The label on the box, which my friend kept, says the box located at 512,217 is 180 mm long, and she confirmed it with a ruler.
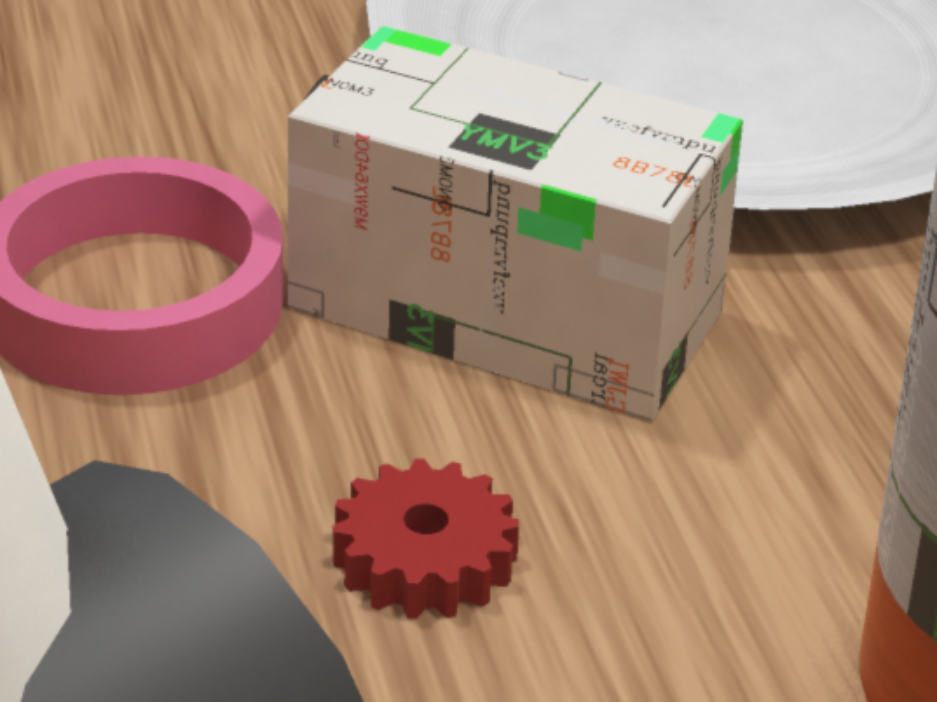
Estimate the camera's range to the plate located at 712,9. 1171 mm
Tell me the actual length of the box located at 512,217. 180 mm
